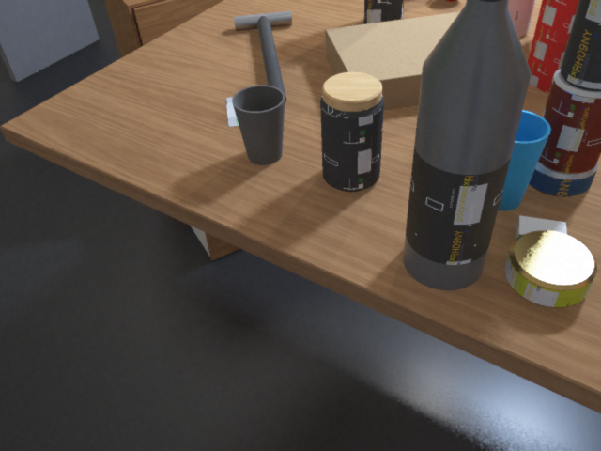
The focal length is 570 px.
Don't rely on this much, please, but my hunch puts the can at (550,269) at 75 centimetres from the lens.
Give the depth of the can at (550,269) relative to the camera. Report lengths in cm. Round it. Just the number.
57
